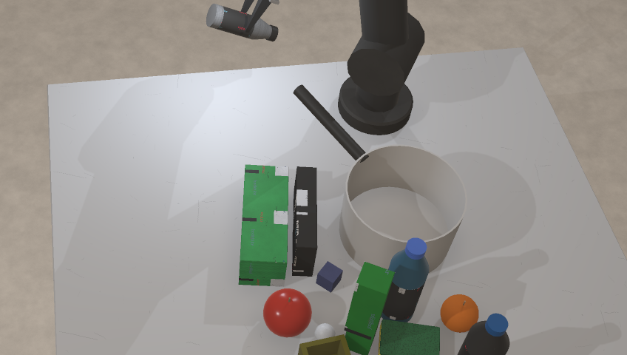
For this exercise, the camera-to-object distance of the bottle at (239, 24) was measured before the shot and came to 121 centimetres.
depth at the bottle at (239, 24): 121 centimetres
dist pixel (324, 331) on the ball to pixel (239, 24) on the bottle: 45 centimetres
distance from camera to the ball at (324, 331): 100 centimetres
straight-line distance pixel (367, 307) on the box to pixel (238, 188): 29 centimetres
